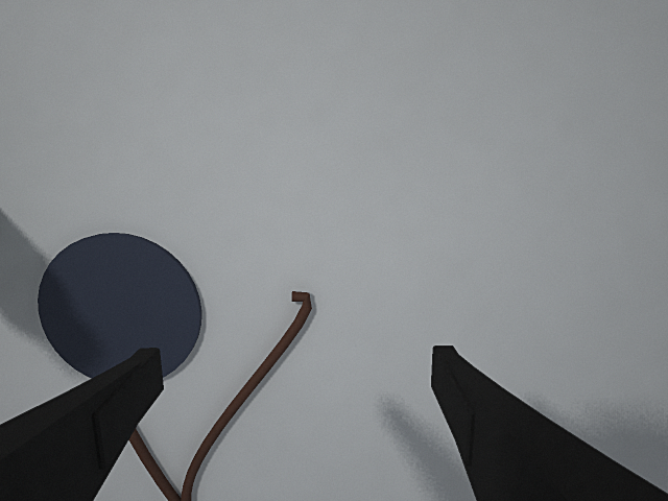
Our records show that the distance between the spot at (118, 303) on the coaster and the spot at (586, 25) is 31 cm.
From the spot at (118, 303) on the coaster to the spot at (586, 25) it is 31 cm.
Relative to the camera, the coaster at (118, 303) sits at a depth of 24.5 cm.
